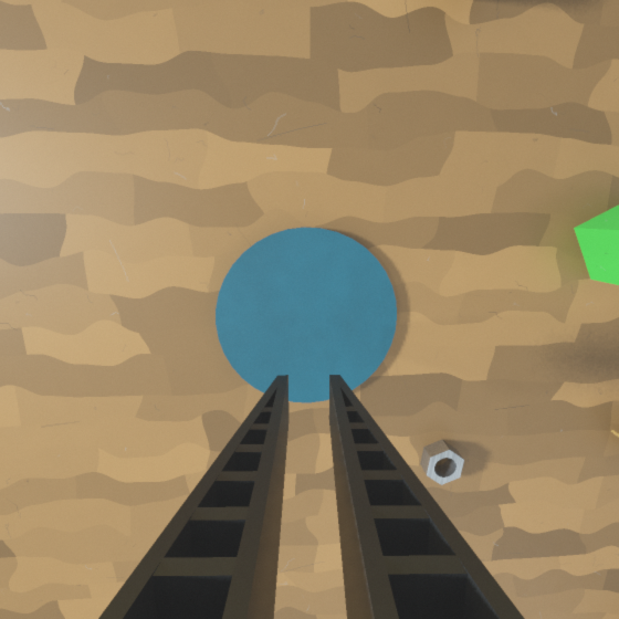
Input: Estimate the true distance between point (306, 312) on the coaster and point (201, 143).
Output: Roughly 0.091 m.
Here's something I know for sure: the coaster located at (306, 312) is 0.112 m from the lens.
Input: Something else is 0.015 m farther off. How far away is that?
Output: 0.127 m.
